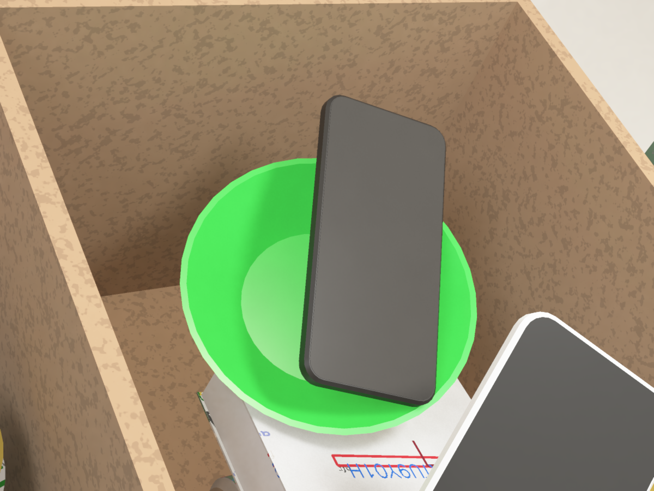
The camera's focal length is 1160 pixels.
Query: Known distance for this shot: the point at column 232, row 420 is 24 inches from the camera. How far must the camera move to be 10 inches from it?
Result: 14 inches
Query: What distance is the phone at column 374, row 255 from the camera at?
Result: approx. 24.2 inches
